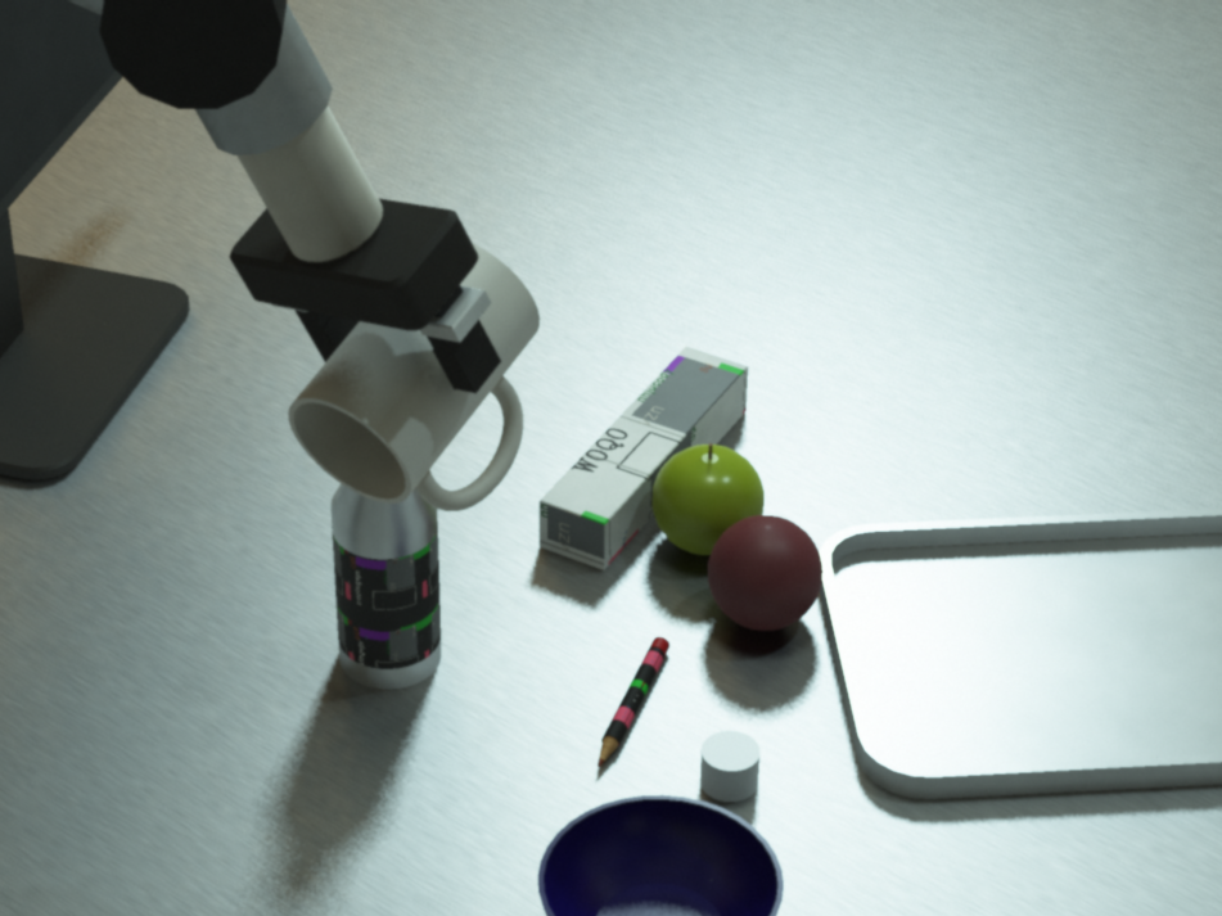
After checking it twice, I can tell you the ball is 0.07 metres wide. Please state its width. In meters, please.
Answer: No need to estimate: it's 0.07 metres.
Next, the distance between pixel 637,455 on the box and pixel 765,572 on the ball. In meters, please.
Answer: It comes to 0.16 metres.
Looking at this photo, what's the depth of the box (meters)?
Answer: The camera is 1.93 metres from the box.
